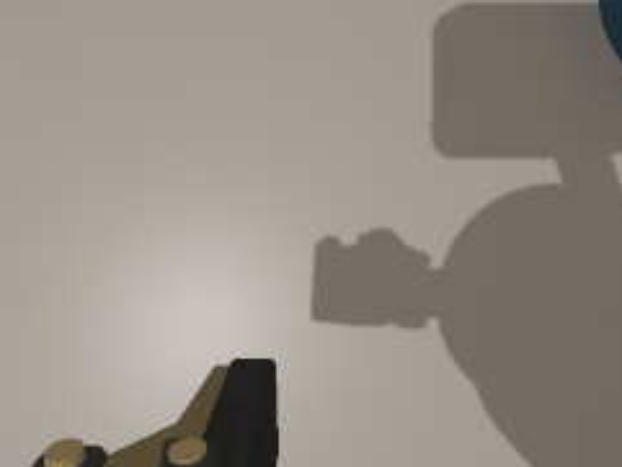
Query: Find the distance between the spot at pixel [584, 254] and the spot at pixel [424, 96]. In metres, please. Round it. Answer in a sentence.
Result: Measured point to point, the spot at pixel [584, 254] and the spot at pixel [424, 96] are 0.08 metres apart.
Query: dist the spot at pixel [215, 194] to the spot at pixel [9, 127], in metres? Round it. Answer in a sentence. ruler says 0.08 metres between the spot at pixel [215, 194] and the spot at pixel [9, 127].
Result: Between the spot at pixel [215, 194] and the spot at pixel [9, 127], the distance is 0.08 metres.
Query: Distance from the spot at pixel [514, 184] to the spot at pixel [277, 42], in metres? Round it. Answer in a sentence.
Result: The direct distance between the spot at pixel [277, 42] and the spot at pixel [514, 184] works out to 0.11 metres.
